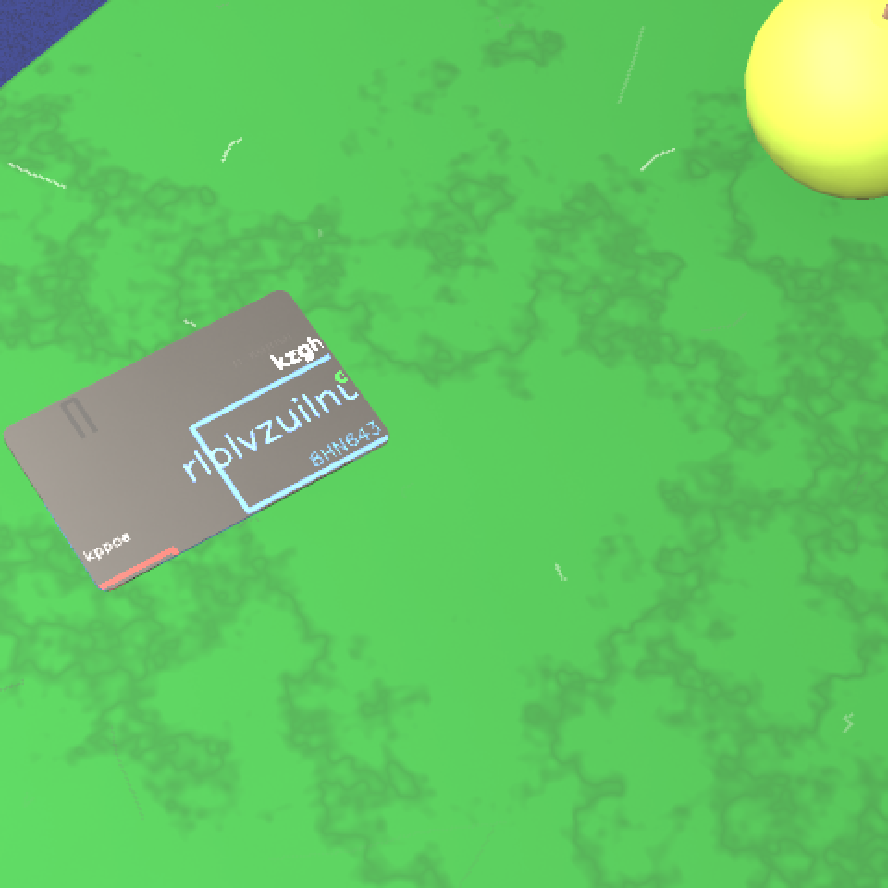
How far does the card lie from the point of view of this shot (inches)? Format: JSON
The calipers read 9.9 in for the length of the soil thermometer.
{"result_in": 25}

